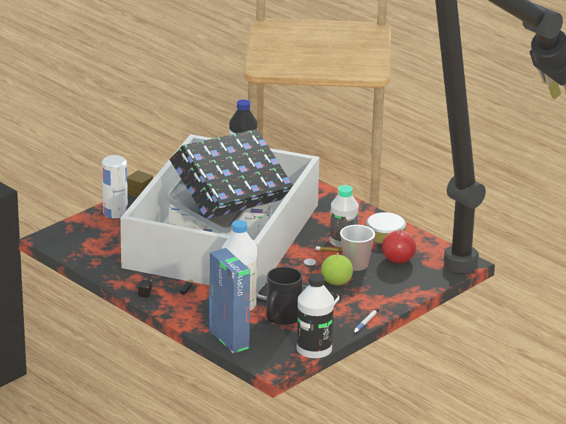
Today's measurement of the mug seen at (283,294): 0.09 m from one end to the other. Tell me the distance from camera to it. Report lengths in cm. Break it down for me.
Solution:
Physical span ≈ 9.0 cm, as given
Edge pixels: (284, 267), (284, 324)
Apparent span = 324 - 267 = 57 px
Focal length ≈ 2090 px
Distance from the camera = focal length × physical span / apparent span = 2090 × 9.0 / 57 = 330.0 cm
